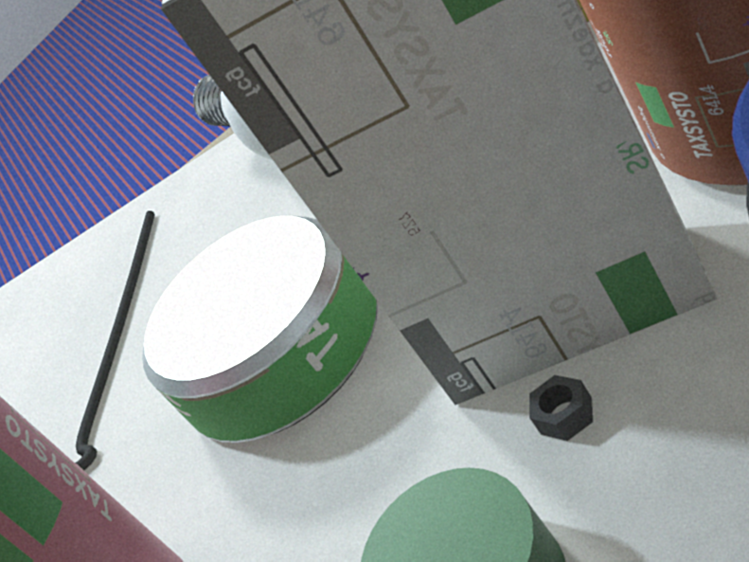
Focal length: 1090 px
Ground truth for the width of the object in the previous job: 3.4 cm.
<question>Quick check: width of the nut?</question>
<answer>approximately 1.8 cm</answer>
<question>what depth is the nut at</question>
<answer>approximately 32 cm</answer>
